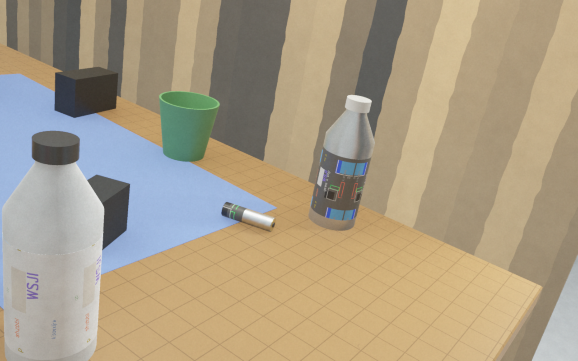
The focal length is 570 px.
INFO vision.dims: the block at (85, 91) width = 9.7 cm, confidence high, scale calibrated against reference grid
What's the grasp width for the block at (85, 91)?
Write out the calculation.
True size ≈ 9.7 cm (your figure)
So the width is 9.7 cm.
